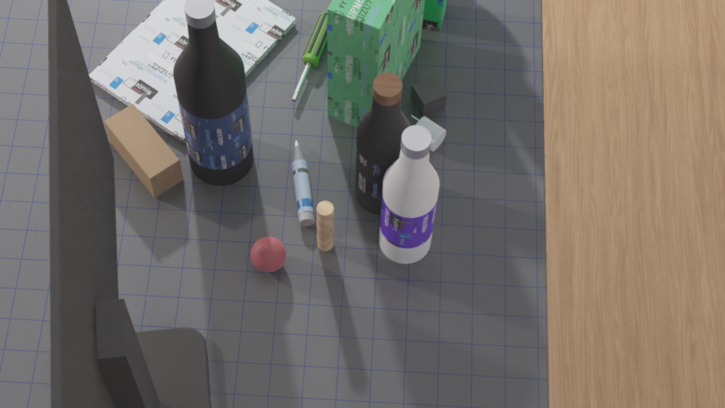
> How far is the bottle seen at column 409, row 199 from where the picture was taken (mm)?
~1366 millimeters
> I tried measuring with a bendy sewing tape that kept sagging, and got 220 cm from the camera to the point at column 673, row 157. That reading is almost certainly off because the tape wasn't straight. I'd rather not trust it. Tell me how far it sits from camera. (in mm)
~2411 millimeters
